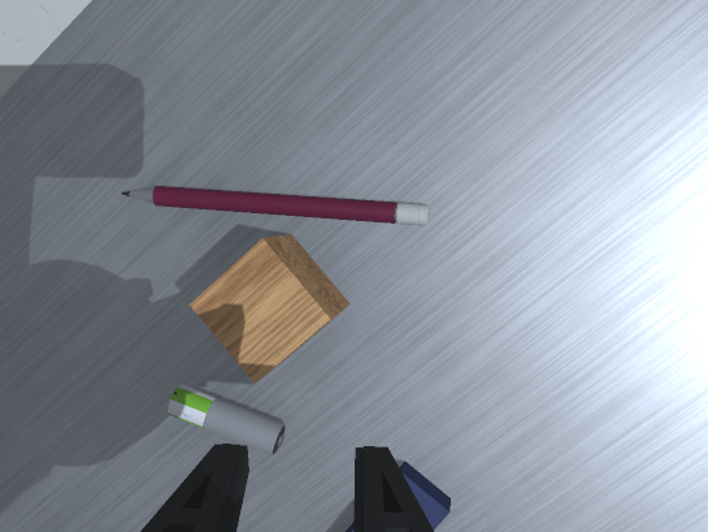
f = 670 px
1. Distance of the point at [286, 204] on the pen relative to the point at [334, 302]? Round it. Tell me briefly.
Roughly 0.05 m in a straight line.
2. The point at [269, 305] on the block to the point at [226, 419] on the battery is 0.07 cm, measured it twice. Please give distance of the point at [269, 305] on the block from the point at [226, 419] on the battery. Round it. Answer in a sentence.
0.07 cm can't be right. It looks like about 0.07 m.
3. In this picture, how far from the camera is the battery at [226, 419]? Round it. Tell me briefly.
0.28 m.
